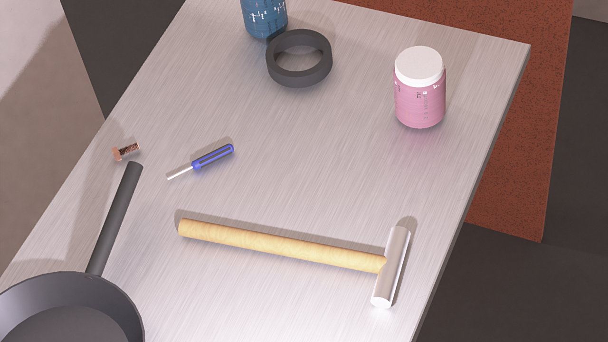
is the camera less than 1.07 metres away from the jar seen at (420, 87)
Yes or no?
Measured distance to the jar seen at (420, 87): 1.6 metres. No.
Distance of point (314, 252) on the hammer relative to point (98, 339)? 0.32 metres
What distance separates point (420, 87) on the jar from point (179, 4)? I get 1.82 metres.
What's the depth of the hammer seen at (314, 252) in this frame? 1.53 metres.
